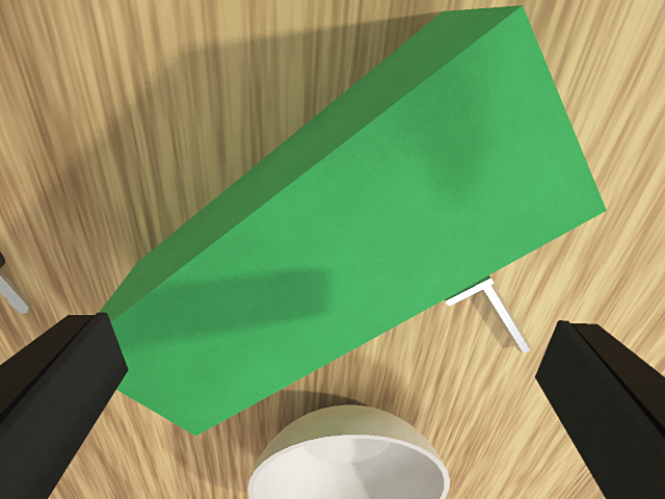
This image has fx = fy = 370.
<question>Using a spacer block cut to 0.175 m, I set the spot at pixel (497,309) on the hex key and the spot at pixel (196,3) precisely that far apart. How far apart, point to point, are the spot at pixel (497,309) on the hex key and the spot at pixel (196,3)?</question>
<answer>0.175 m</answer>
